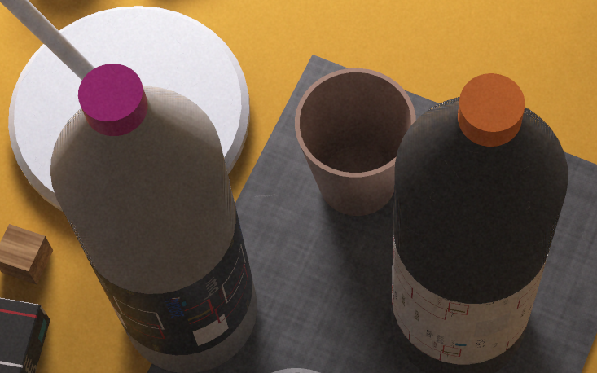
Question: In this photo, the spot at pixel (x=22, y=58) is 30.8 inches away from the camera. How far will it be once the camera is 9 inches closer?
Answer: 21.8 inches

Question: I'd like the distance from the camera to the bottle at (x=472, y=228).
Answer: 20.8 inches

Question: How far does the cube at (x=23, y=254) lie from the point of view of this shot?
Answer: 28.2 inches

